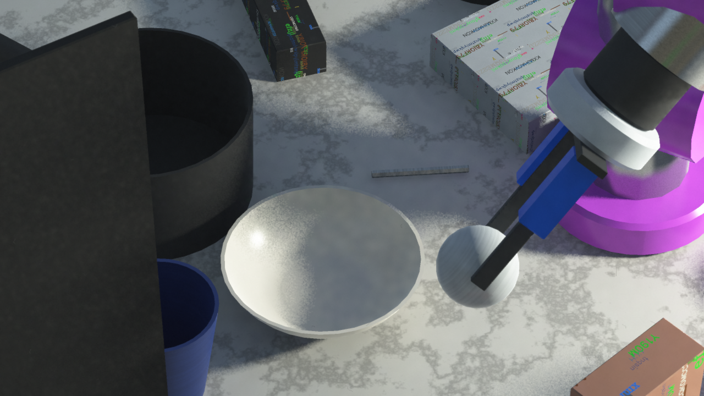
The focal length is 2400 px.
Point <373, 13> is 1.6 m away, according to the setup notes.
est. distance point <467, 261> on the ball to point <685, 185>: 0.29 m
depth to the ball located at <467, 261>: 1.2 m
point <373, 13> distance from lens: 1.6 m
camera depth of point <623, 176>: 1.43 m
